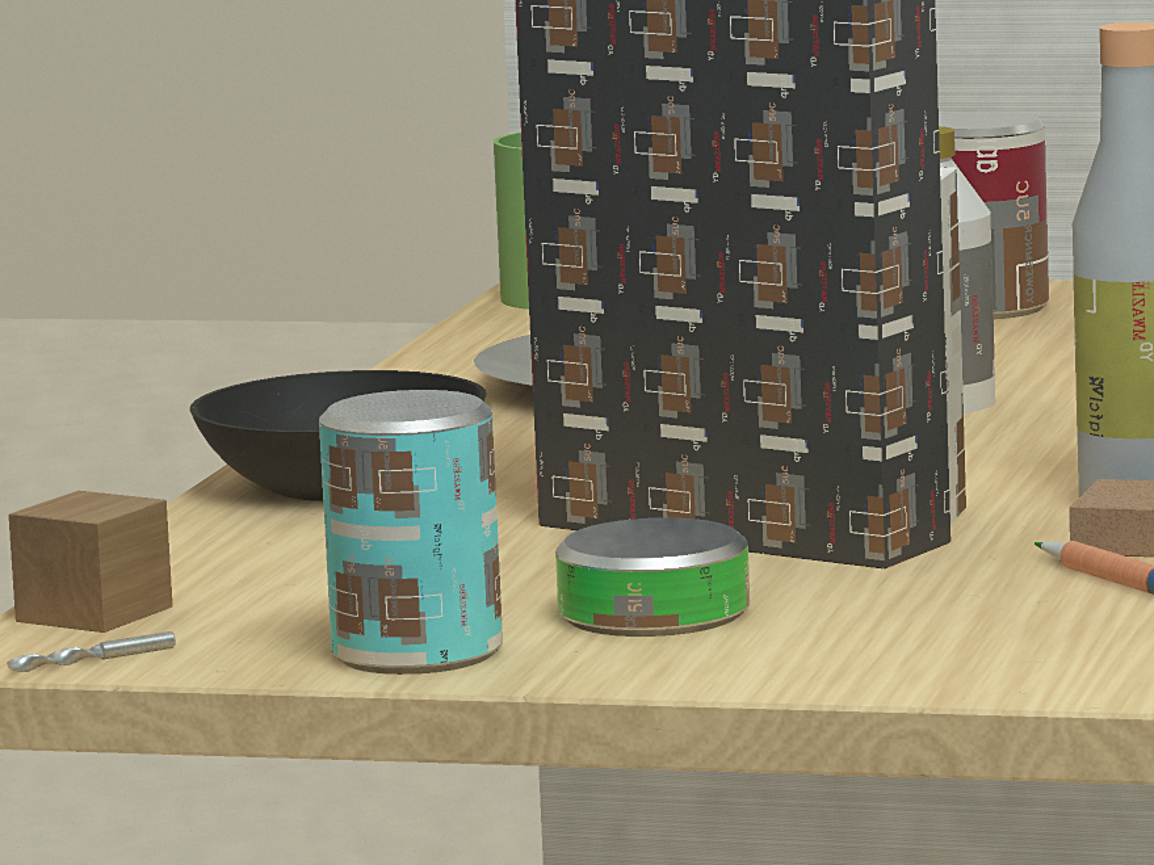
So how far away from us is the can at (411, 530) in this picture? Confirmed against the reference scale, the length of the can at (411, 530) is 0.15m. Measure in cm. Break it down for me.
Physical span = 15.0 cm (from the question)
Opposite edges: (404, 390), (419, 672)
Span in the image = √((419 - 404)² + (672 - 390)²) = 282 px
Focal length ≈ 5090 px
Distance from the camera = focal length · physical span / span in the image = 5090 · 15.0 / 282 = 270.7 cm
